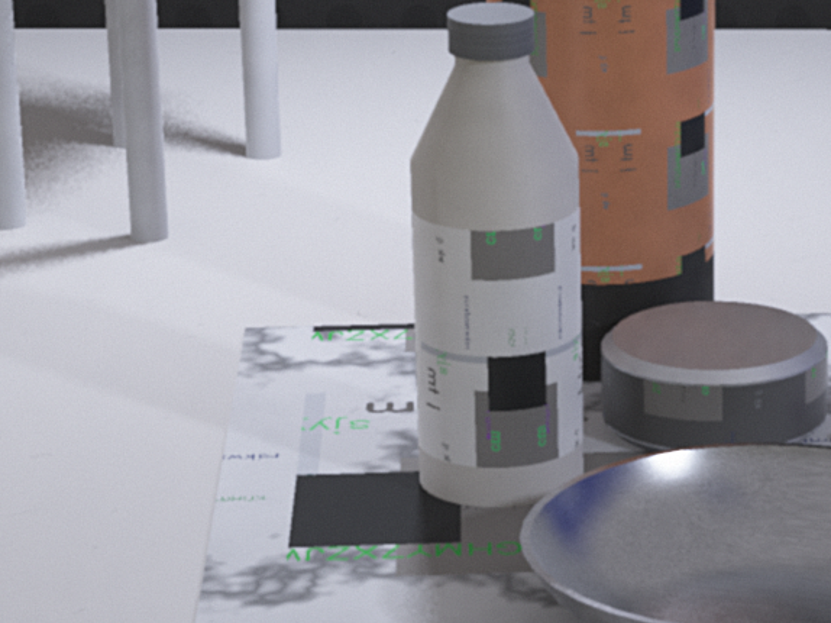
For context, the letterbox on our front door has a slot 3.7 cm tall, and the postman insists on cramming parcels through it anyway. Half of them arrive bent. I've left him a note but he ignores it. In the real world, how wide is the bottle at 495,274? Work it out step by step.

Distance from the camera ~ 123.5 cm
Opposite edges: (413, 256), (579, 253)
Span in pixels = sqrt((579 - 413)**2 + (256 - 253)**2) = 166 px
Focal length ~ 3530 px
Actual span = distance from the camera * span in pixels / focal length = 123.5 * 166 / 3530 = 5.8 cm
